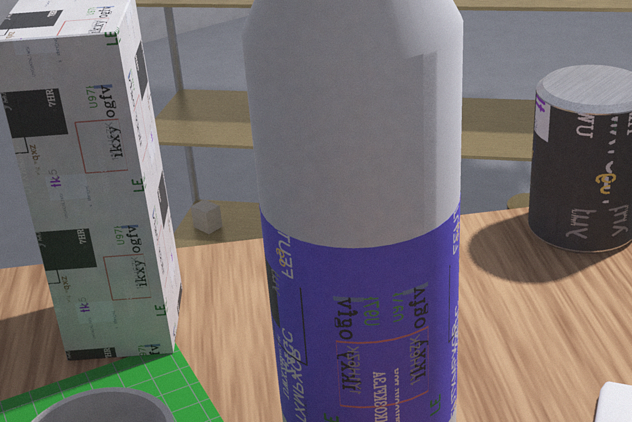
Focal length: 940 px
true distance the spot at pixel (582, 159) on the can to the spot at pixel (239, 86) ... 256.5 cm
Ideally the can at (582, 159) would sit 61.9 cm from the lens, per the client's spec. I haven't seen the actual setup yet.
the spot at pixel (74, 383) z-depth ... 55.3 cm
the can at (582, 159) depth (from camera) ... 59.8 cm
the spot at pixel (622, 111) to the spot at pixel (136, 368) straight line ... 33.5 cm
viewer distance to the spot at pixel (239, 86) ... 309.9 cm
